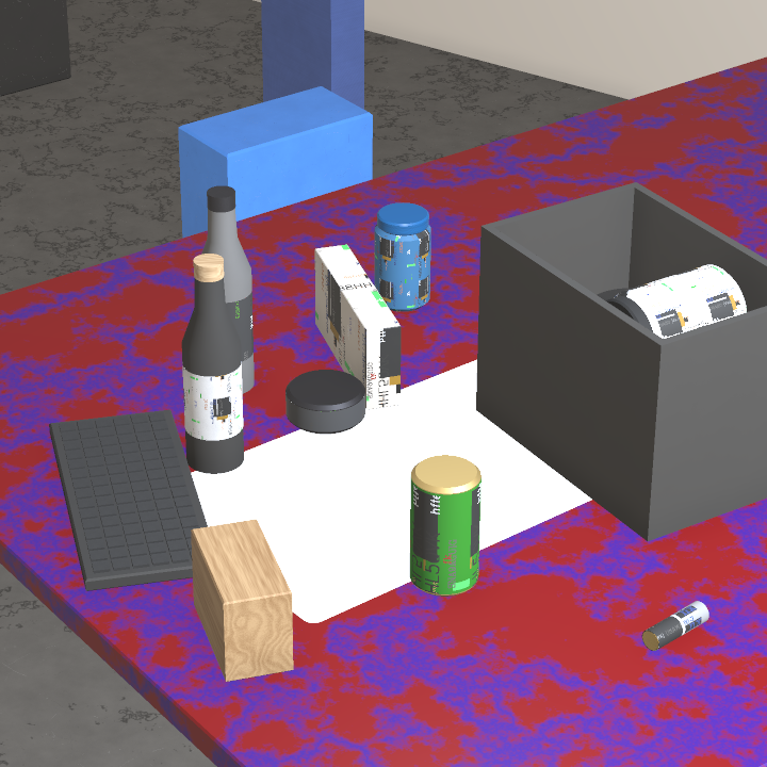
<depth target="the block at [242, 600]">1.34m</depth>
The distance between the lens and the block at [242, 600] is 1.34m.
